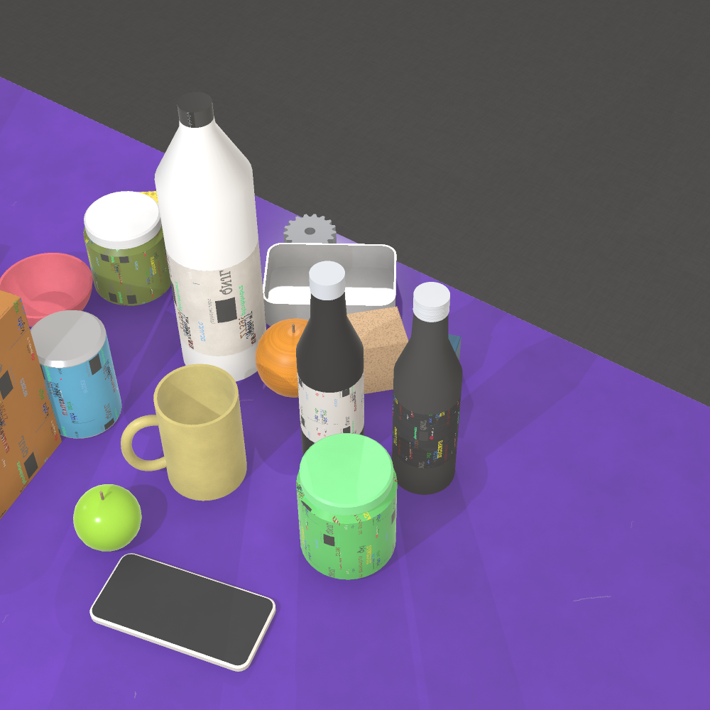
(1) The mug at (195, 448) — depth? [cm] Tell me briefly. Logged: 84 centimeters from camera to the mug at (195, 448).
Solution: No need to estimate: it's 84 centimeters.
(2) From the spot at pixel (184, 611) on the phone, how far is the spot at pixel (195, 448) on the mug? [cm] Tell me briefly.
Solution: I get 11 centimeters.
